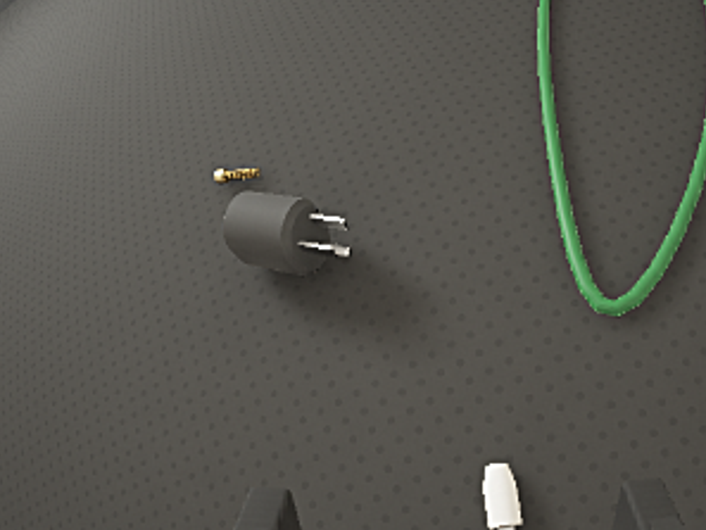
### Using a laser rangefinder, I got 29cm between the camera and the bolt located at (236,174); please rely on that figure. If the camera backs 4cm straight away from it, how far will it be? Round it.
33cm

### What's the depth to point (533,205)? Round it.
22cm

